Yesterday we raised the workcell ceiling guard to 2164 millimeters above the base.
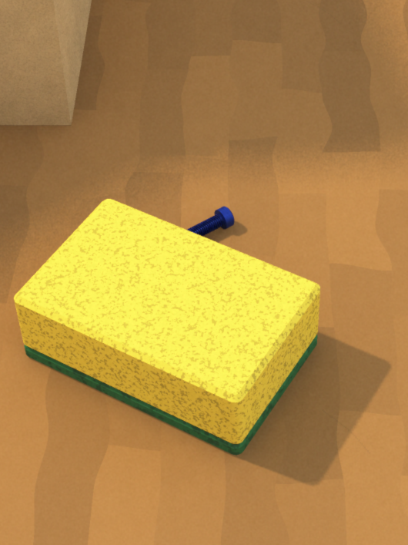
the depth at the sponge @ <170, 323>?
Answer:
About 448 millimeters.
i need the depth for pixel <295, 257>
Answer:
About 517 millimeters.
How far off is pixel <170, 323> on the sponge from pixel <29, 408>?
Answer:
About 67 millimeters.
